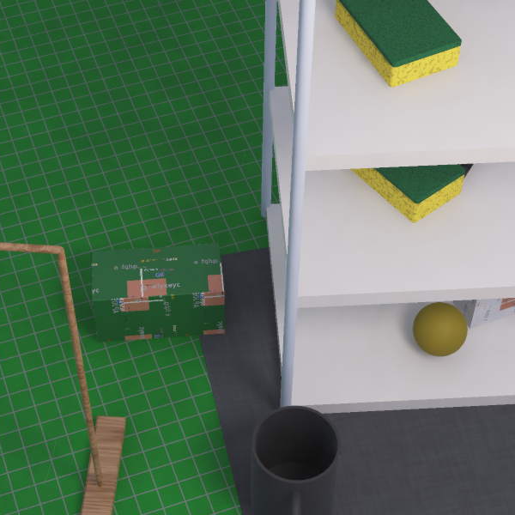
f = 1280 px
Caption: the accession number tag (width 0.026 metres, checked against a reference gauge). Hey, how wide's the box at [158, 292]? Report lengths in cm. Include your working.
Distance: about 133.0 cm
Endpoints: (91, 297), (223, 288)
Size in pixels = sqrt((223 - 91)^2 + (297 - 288)^2) = 132 px
Actual size = distance * size in pixels / focal length = 133.0 * 132 / 1280 = 13.7 cm
